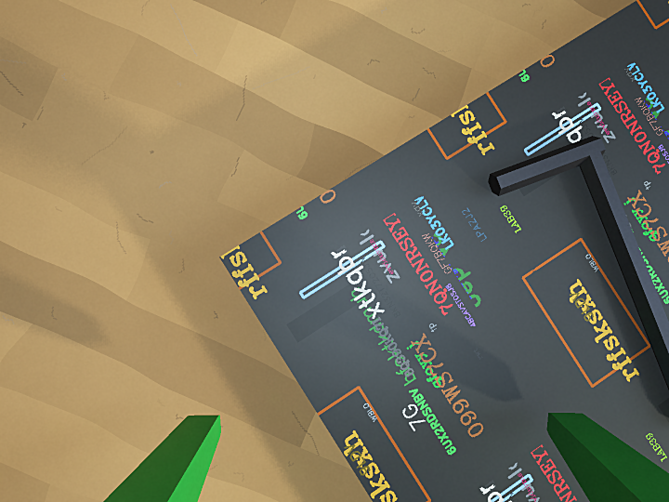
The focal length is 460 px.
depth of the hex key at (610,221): 11.8cm
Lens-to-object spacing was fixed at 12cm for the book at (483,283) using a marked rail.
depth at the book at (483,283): 12cm
